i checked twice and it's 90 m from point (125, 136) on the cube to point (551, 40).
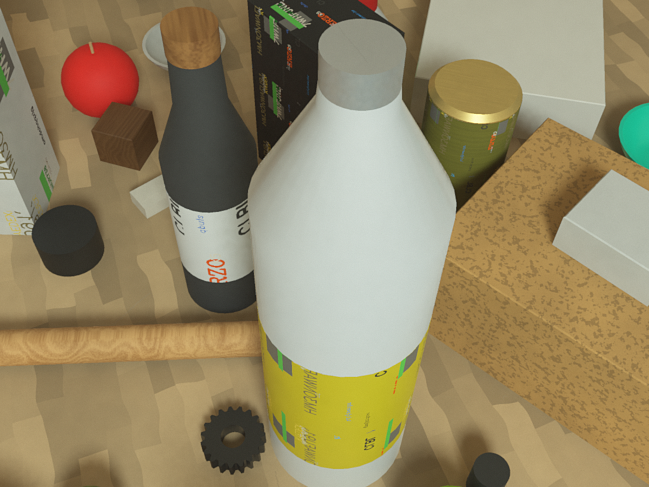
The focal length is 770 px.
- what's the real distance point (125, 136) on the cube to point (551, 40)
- I think there's been a mix-up: it looks like 0.378 m, not 90 m.
